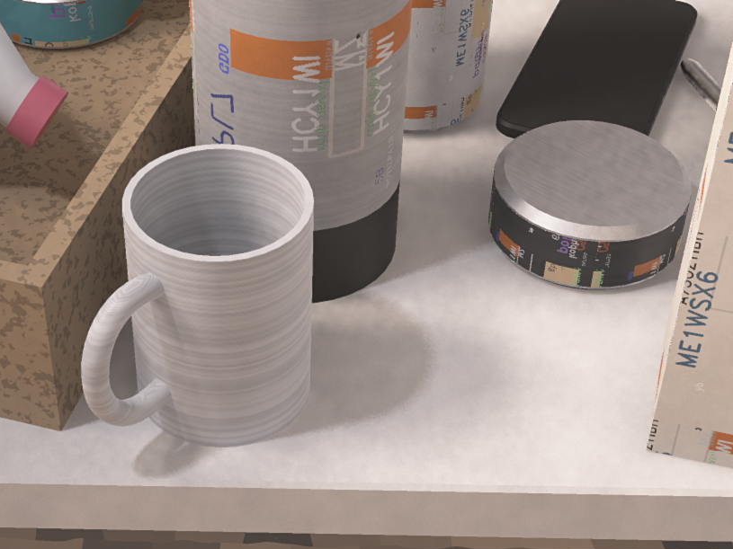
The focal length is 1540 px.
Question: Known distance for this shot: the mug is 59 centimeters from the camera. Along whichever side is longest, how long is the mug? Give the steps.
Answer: Depth = 59.0 cm (as stated)
Edges: (193, 443), (201, 145)
Size in the image = √((201 − 193)² + (443 − 145)²) = 298 px
True size = depth × size in the image ÷ focal length = 59.0 × 298 ÷ 1540 = 11.4 cm
